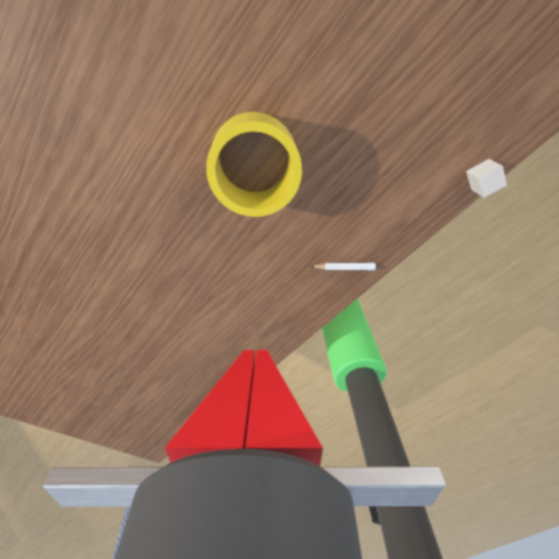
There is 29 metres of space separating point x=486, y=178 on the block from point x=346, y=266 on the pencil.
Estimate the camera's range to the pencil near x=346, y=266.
About 0.449 metres.

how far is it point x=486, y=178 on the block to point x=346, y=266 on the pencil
It looks closer to 0.184 metres, so I'd double-check that 29 metres.

